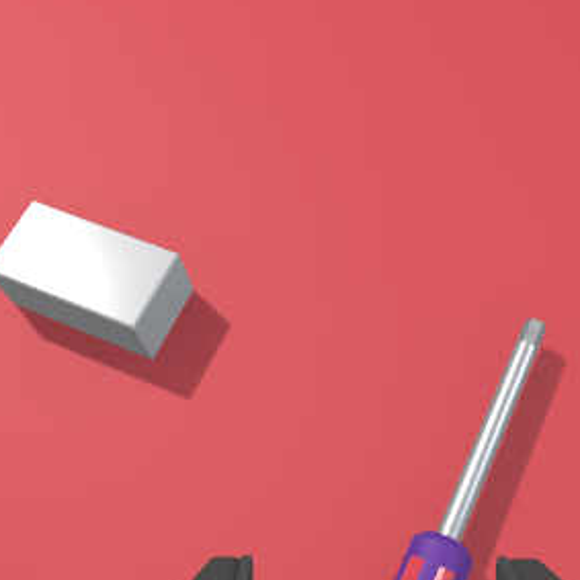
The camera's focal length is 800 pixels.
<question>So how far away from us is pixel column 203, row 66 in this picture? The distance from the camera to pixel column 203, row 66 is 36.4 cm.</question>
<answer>36.4 cm</answer>
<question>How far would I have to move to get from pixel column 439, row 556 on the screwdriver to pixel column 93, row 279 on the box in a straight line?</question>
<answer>14.9 cm</answer>
